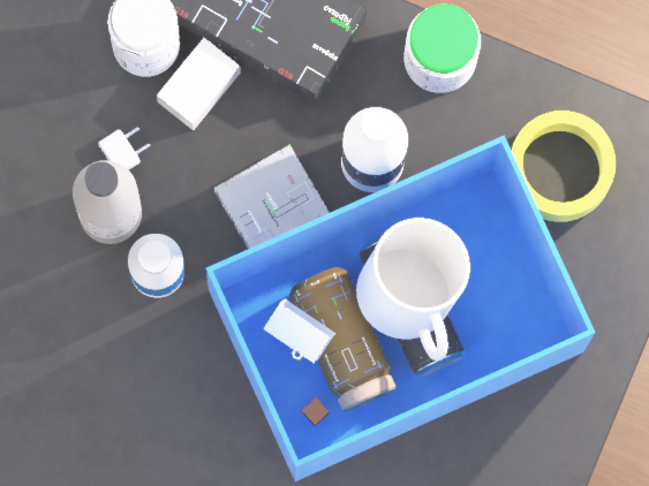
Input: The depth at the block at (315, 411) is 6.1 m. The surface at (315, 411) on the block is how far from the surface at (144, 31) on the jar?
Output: 0.55 m
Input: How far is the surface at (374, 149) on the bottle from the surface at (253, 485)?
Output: 0.5 m
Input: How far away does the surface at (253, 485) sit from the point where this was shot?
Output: 6.12 m
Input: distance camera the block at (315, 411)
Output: 6.1 m
